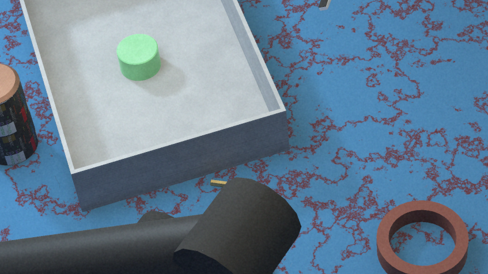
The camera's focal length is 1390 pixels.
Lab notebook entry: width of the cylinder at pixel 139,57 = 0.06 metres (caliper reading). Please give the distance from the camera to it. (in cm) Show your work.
True size = 6.0 cm, as given
Edges: (119, 61), (158, 53)
Apparent size = √((158 − 119)² + (61 − 53)²) = 40 px
Depth = focal length × true size / apparent size = 1390 × 6.0 / 40 = 208.5 cm
